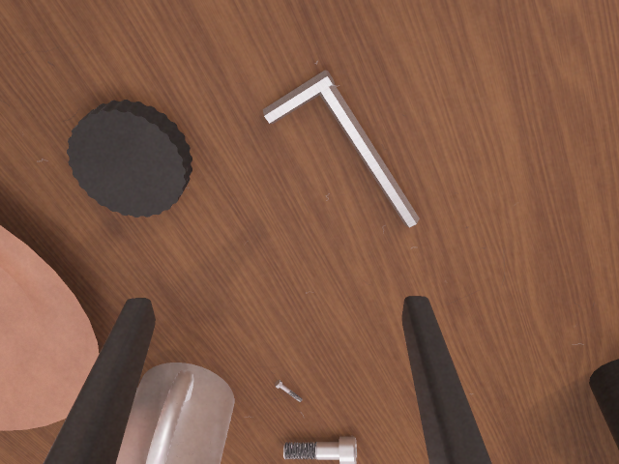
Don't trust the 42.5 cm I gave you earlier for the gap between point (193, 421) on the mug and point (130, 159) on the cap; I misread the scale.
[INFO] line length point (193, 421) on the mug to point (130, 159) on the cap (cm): 16.2
